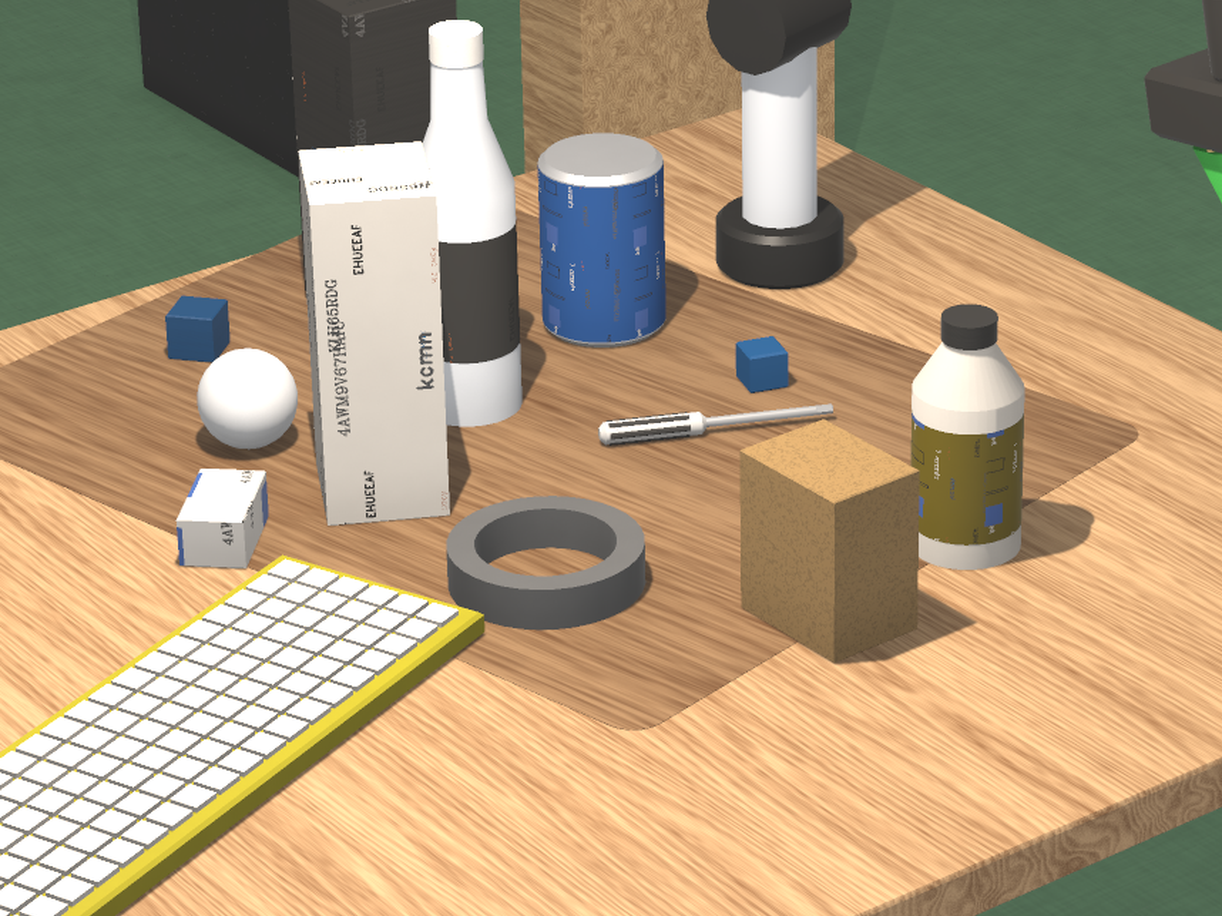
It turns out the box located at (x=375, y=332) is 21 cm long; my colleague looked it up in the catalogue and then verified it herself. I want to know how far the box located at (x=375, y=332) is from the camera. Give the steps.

Real size ≈ 21.0 cm (your figure)
Edge pixels: (365, 146), (387, 520)
Apparent size = √((387 − 365)² + (520 − 146)²) = 375 px
Focal length ≈ 4310 px
Distance from the camera = focal length × real size / apparent size = 4310 × 21.0 / 375 = 241.4 cm
